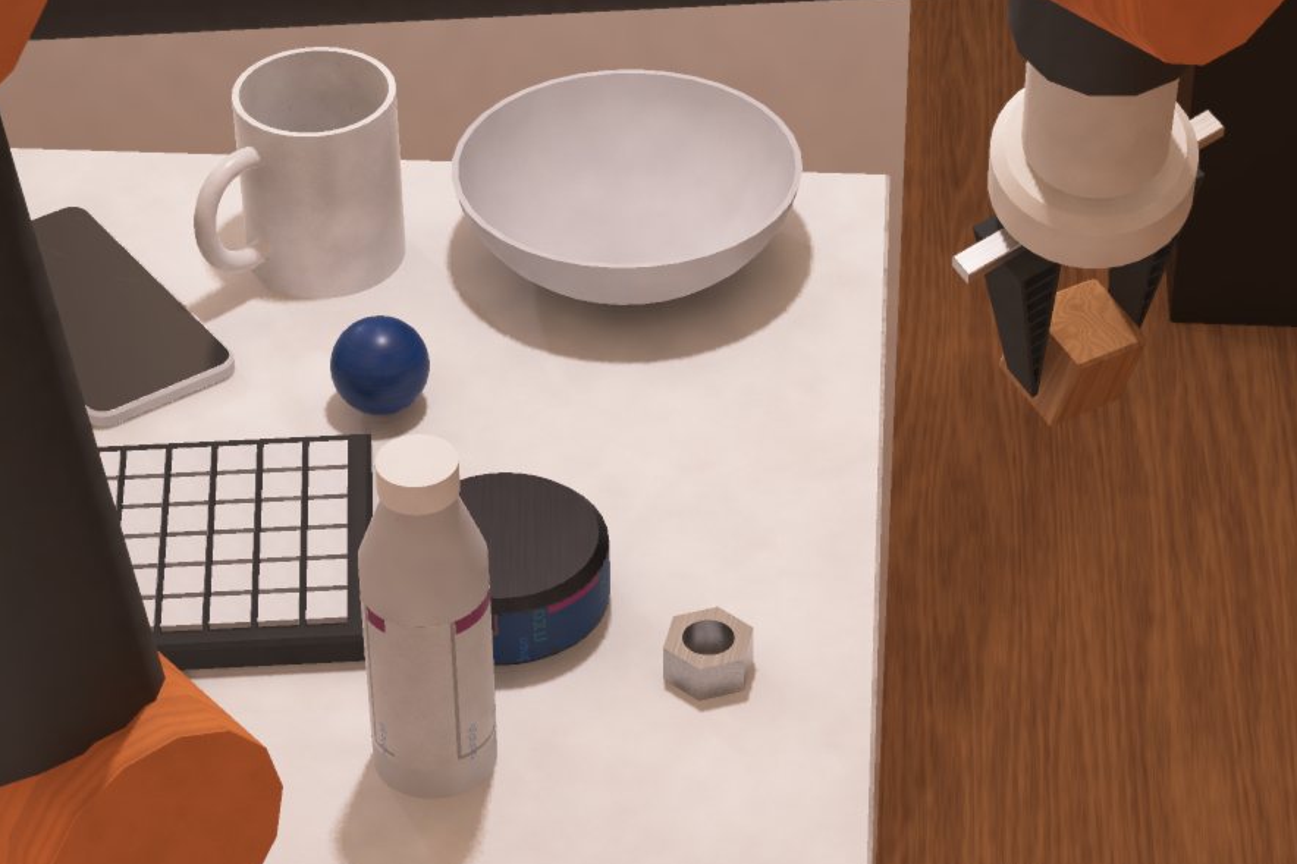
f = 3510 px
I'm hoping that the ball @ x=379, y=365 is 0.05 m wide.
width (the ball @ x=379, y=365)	0.04 m
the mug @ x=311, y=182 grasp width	0.09 m
